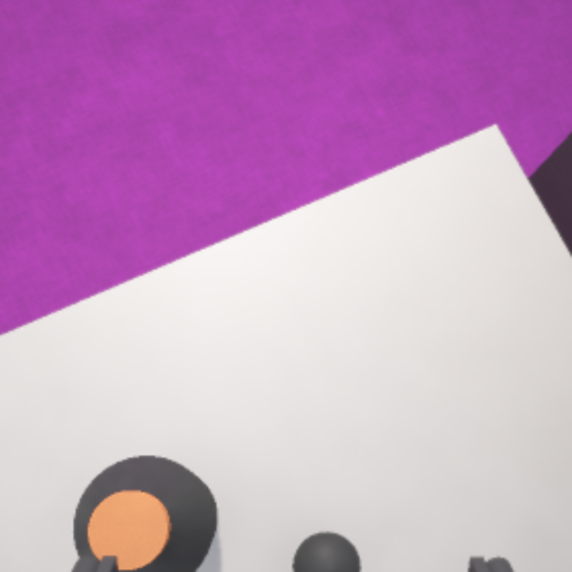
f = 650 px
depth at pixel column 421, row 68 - 126.2 cm
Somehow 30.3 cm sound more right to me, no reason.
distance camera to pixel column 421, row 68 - 126.2 cm
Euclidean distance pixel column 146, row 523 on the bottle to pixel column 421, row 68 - 116.8 cm
